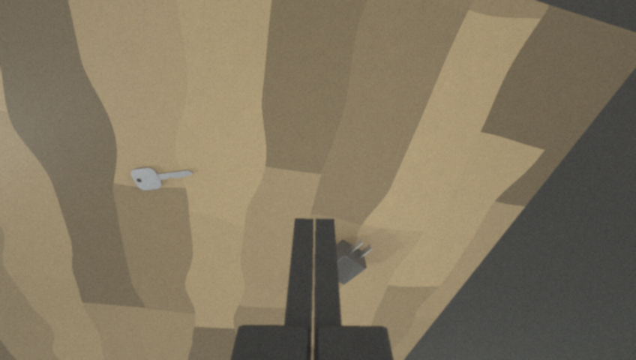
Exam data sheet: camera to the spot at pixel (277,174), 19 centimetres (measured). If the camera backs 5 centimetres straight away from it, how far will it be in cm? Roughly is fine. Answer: 24
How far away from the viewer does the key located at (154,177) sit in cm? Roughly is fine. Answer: 18
